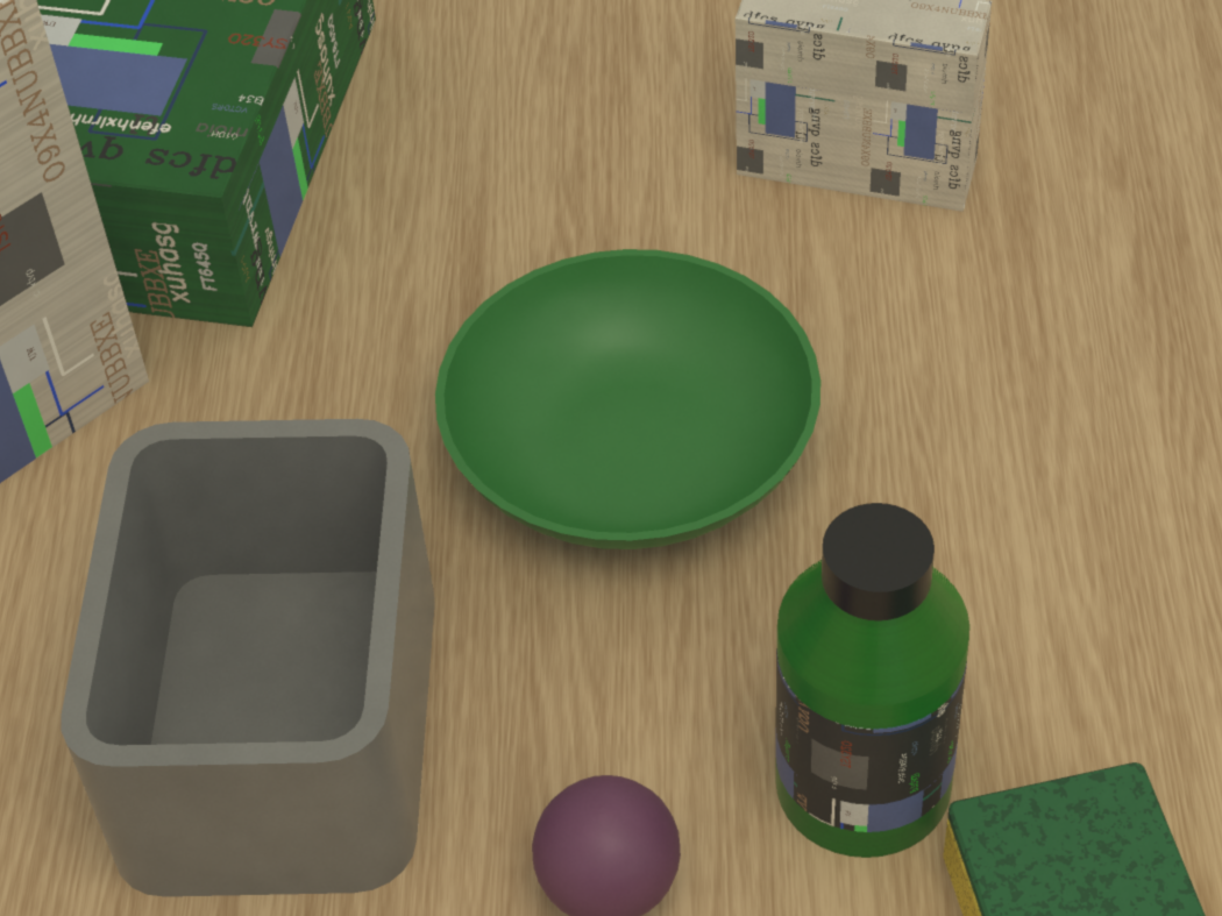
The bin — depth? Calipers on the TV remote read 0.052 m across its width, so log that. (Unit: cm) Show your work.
Physical span ≈ 11.0 cm
Opposite edges: (72, 658), (430, 658)
Span in the image = 430 - 72 = 358 px
Focal length ≈ 2410 px
Depth = focal length * physical span / span in the image = 2410 * 11.0 / 358 = 74.1 cm
